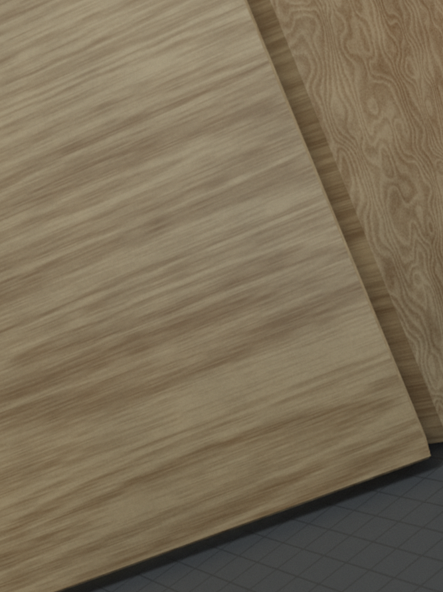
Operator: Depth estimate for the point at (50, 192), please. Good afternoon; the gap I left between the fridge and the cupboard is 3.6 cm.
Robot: 31.5 cm
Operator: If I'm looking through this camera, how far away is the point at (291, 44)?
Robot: 31.3 cm
